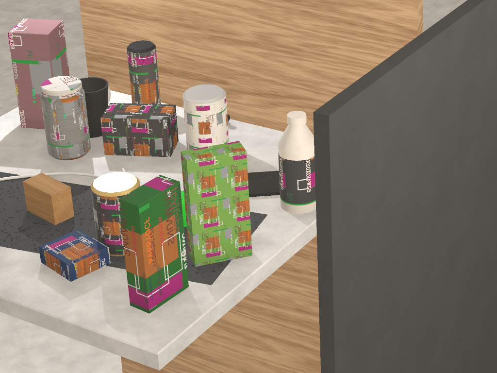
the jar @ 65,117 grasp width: 0.07 metres
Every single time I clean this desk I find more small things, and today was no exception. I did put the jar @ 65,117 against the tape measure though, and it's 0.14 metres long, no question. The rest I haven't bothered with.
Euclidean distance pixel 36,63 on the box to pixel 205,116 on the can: 0.33 metres
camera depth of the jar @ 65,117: 2.19 metres
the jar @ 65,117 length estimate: 0.14 metres
